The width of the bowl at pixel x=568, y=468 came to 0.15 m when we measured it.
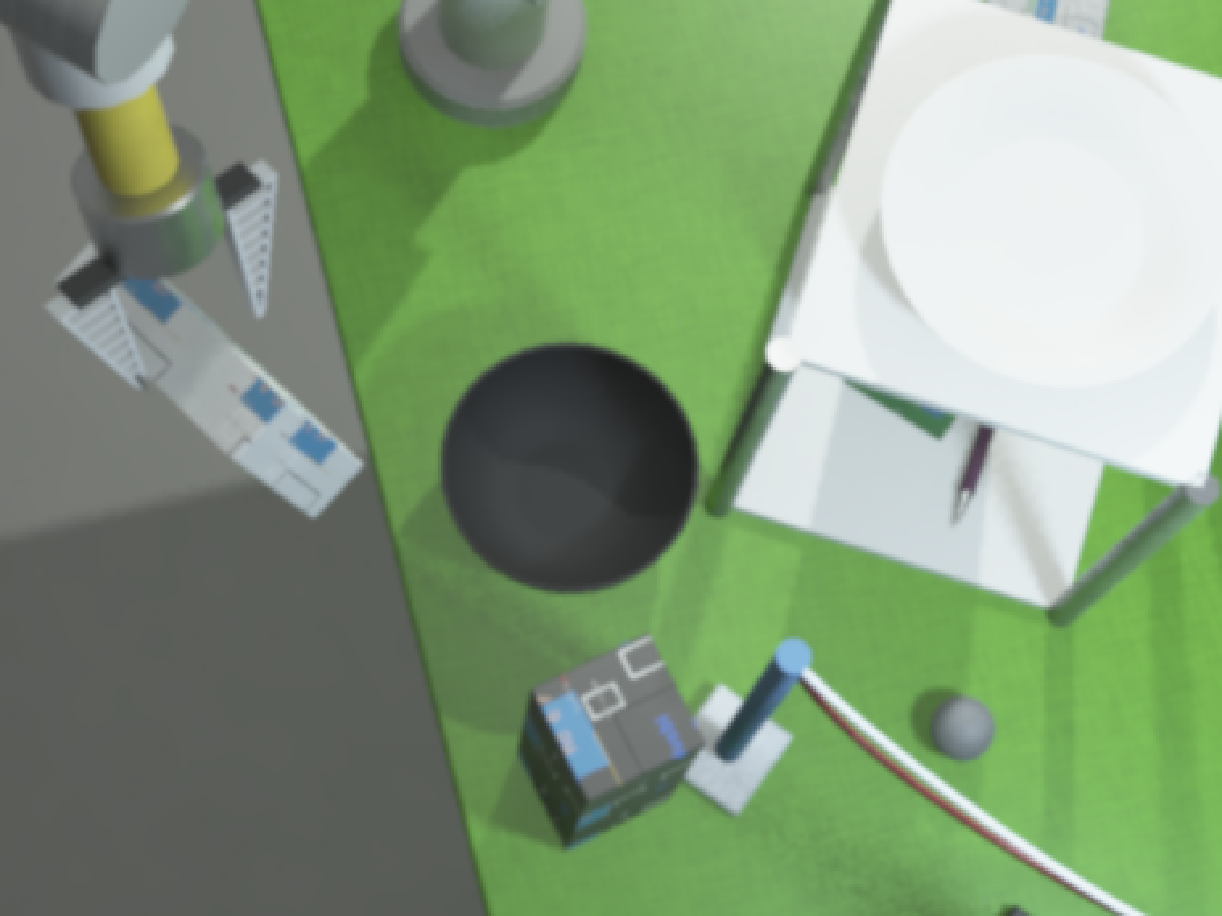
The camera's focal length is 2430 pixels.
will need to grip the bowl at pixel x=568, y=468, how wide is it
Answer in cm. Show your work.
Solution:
True size = 15.0 cm (from the question)
There's nothing to calculate: the width is 15.0 cm.
